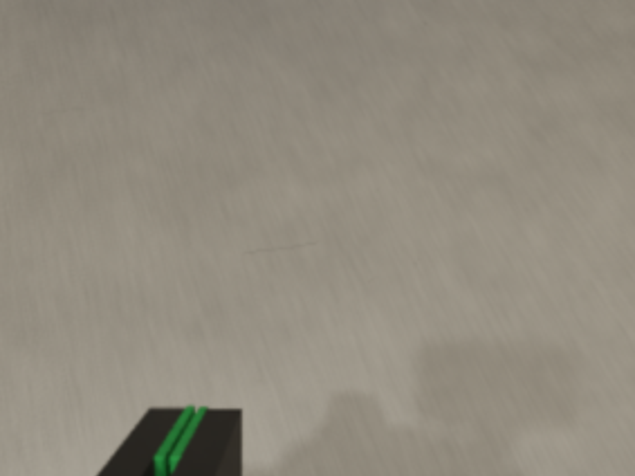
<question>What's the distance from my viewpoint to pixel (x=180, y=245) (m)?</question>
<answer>0.372 metres</answer>
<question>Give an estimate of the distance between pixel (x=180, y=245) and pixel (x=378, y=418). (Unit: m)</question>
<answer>0.145 metres</answer>
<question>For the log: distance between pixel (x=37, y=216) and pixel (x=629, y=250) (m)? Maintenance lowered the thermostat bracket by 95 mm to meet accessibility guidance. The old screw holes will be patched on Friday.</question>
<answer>0.333 metres</answer>
